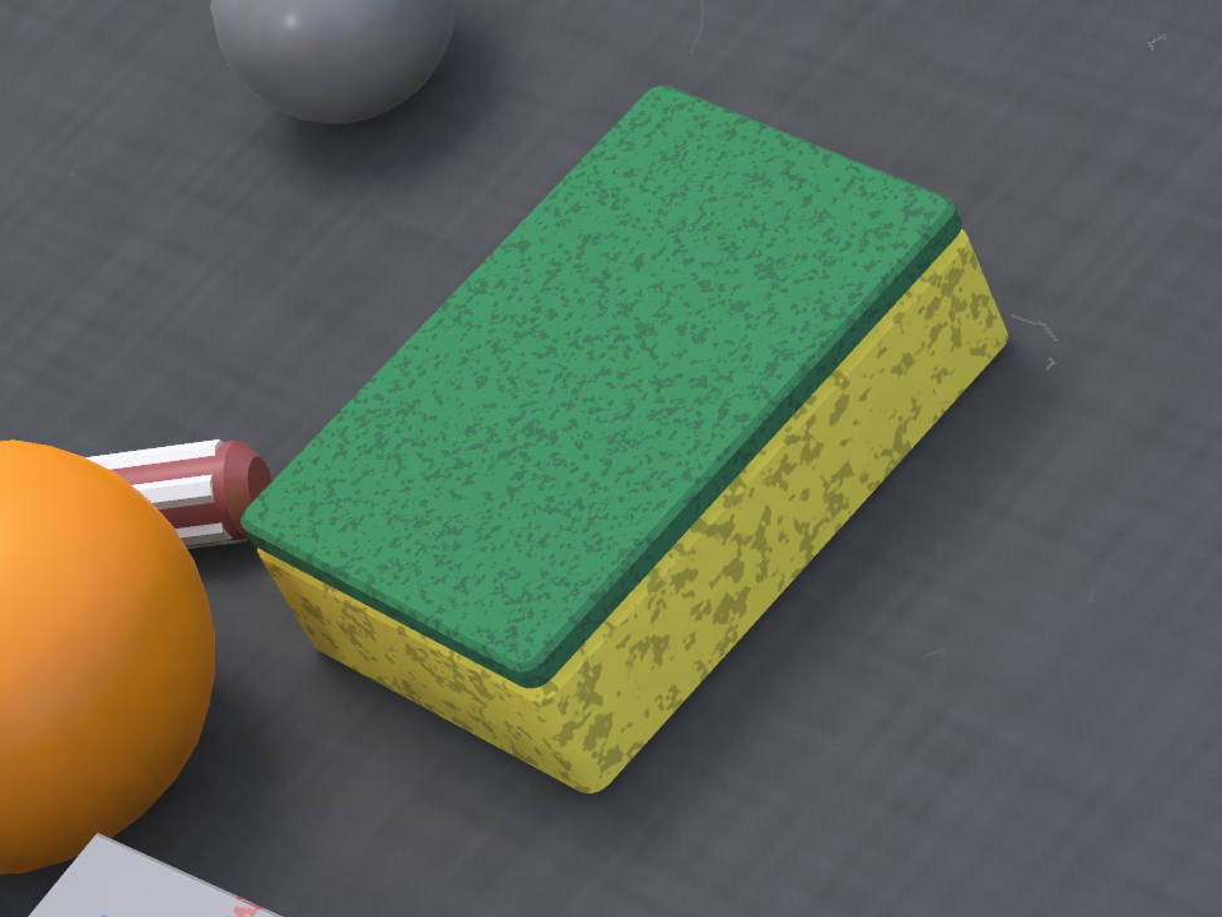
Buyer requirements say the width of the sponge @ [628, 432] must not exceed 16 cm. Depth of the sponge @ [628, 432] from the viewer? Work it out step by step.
Physical size ≈ 7.4 cm
Edges: (469, 276), (798, 573)
Size in the image = sqrt((798 - 469)^2 + (573 - 276)^2) = 443 px
Focal length ≈ 5020 px
Depth = focal length * physical size / size in the image = 5020 * 7.4 / 443 = 83.9 cm
